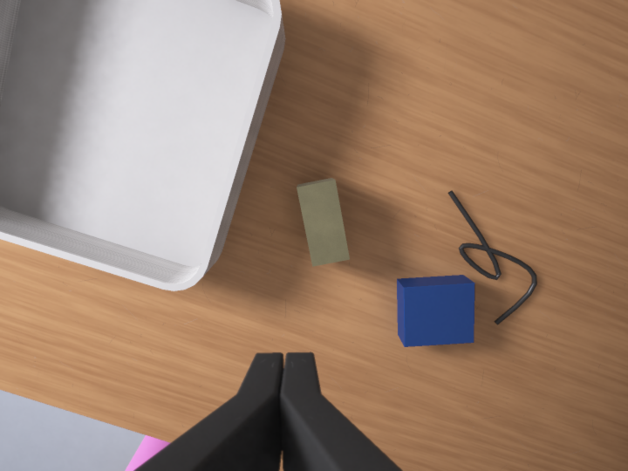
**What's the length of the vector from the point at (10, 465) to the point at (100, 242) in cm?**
The direct distance between the point at (10, 465) and the point at (100, 242) works out to 171.1 centimetres.

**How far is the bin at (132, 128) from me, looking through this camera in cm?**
The bin at (132, 128) has a depth from the camera of 42.9 centimetres.

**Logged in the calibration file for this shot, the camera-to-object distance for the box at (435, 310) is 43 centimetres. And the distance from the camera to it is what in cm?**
The depth of the box at (435, 310) is 43 centimetres.

